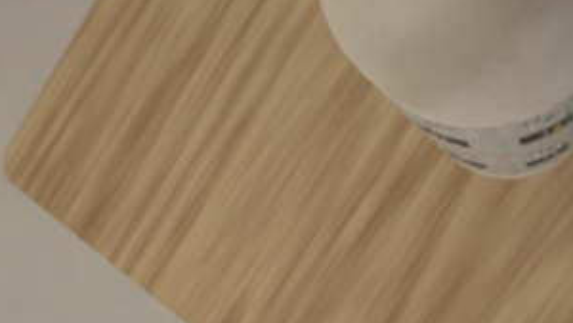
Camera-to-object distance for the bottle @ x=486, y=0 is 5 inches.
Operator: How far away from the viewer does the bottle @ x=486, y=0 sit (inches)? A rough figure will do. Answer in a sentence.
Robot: You said it's 5 inches.
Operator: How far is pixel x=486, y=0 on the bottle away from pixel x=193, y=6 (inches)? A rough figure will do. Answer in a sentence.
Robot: I get 9 inches.
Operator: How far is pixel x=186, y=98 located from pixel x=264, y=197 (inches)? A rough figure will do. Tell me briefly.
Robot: 2 inches
